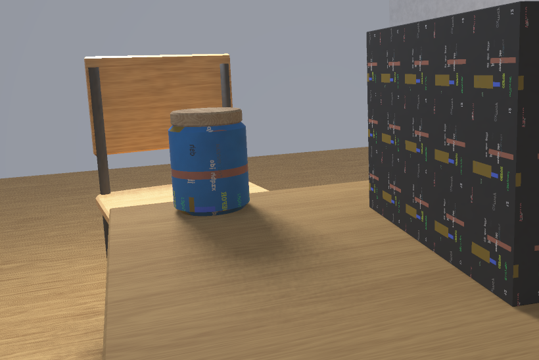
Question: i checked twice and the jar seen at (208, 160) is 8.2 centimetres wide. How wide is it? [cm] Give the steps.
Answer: Physical size = 8.2 cm, as given
Answer: 8.2 cm
